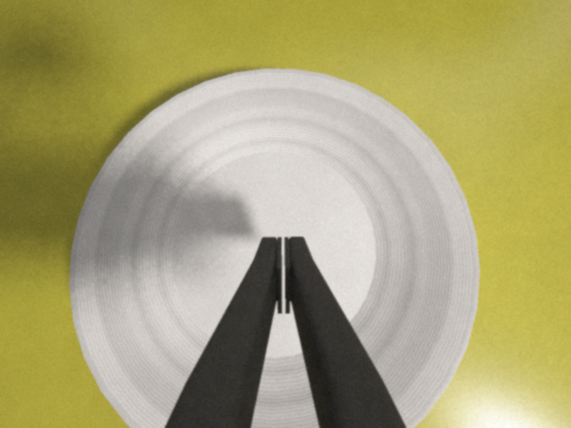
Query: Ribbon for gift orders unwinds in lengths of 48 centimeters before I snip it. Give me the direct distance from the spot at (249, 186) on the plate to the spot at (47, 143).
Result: 15.1 centimeters
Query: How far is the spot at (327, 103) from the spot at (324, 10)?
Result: 9.5 centimeters
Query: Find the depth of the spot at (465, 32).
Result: 18.9 centimeters
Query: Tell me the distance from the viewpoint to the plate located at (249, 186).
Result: 16.6 centimeters
